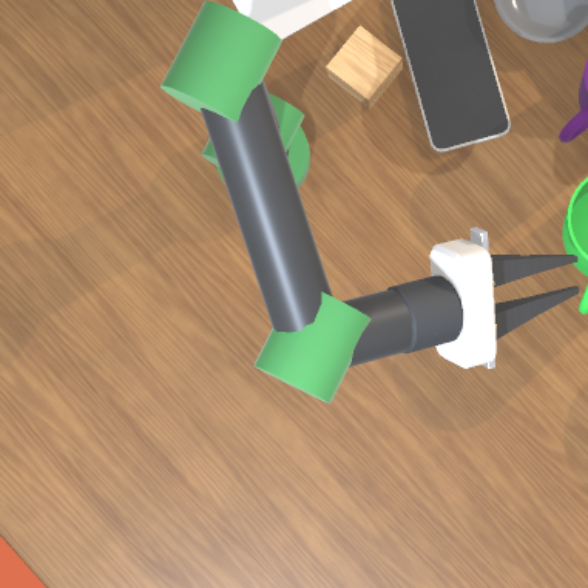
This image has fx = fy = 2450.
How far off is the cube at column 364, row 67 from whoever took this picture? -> The depth is 212 cm.
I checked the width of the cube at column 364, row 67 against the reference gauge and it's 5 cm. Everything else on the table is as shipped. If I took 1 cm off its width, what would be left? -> It works out to 4 cm.
